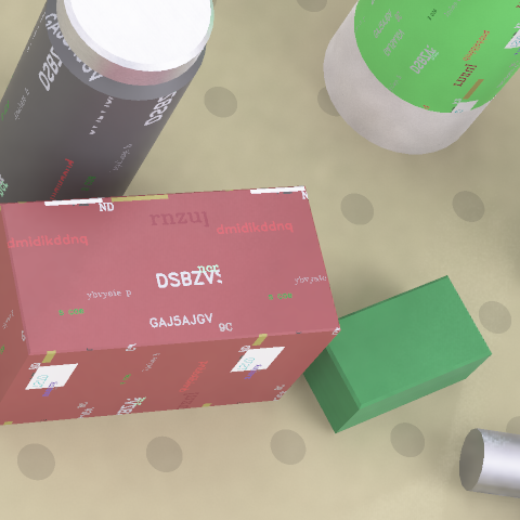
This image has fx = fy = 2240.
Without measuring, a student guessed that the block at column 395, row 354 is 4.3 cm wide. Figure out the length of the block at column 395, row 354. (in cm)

7.6 centimetres

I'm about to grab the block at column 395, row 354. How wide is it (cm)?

4.5 centimetres

